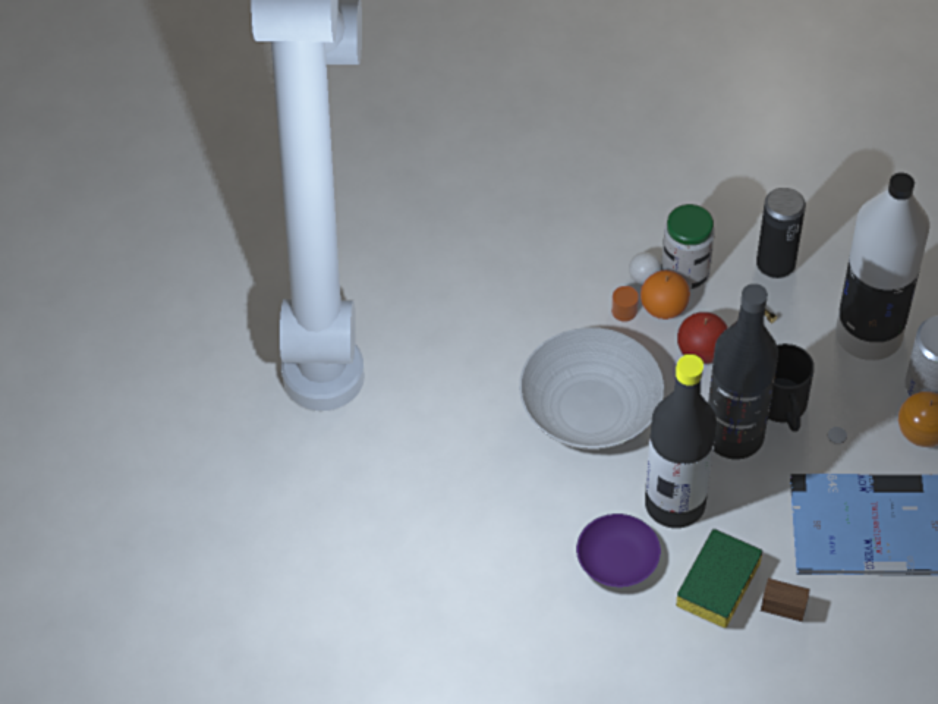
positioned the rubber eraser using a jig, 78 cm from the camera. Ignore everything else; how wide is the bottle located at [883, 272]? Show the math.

Distance from the camera ≈ 283.0 cm
Edge pixels: (849, 258), (917, 274)
Span in the image = √((917 − 849)² + (274 − 258)²) = 70 px
Focal length ≈ 2300 px
Real span = distance from the camera × span in the image ÷ focal length = 283.0 × 70 ÷ 2300 = 8.6 cm
